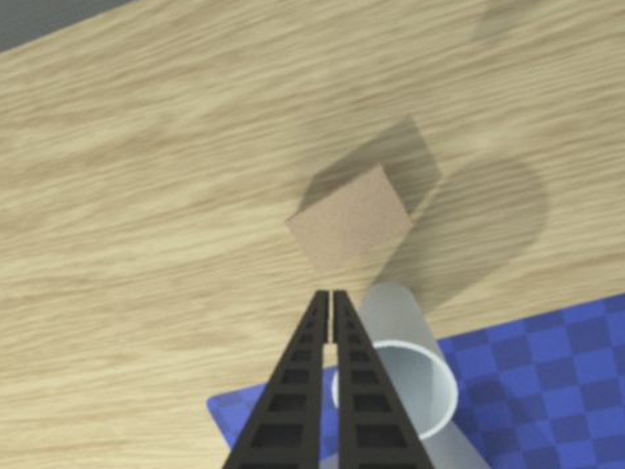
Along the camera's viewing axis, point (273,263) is 29.6 centimeters out.
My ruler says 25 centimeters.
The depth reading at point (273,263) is 25 centimeters.
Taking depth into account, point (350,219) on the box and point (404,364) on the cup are 10 centimeters apart.
